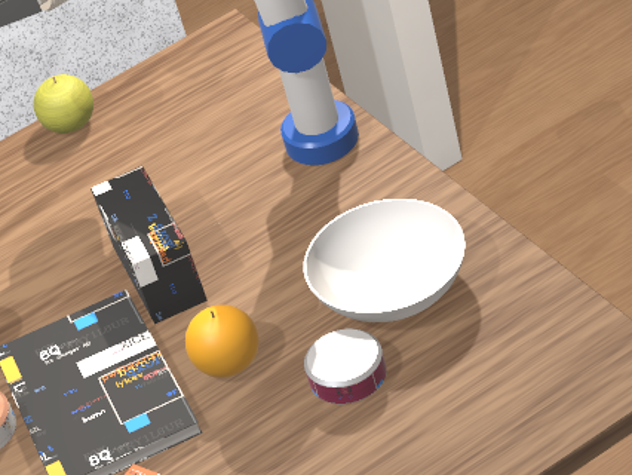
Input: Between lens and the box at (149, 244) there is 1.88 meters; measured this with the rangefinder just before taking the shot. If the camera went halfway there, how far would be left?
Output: 0.94 meters
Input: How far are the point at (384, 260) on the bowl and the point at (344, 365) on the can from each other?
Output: 0.16 meters
